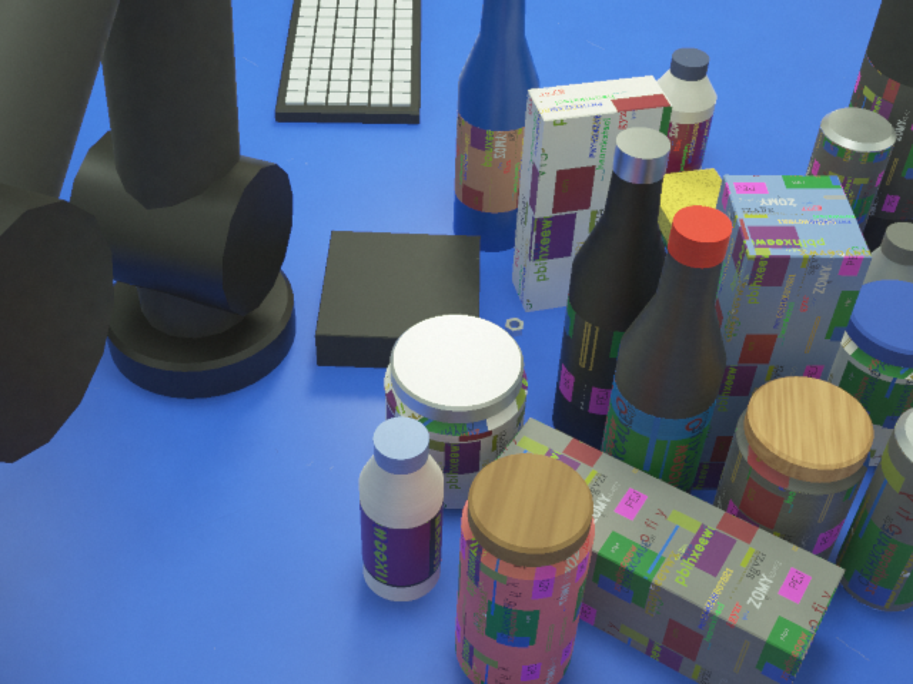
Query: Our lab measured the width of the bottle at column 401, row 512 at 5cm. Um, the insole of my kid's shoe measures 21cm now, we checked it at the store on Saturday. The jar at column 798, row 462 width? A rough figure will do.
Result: 8cm
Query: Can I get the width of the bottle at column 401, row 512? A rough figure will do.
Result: 5cm
